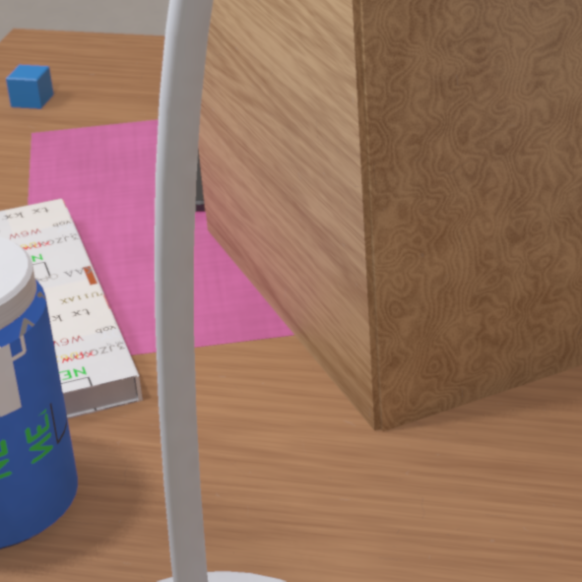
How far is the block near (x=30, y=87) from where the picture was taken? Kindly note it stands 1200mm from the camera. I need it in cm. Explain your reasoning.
Distance = 120.0 cm, as given
Answer: 120.0 cm
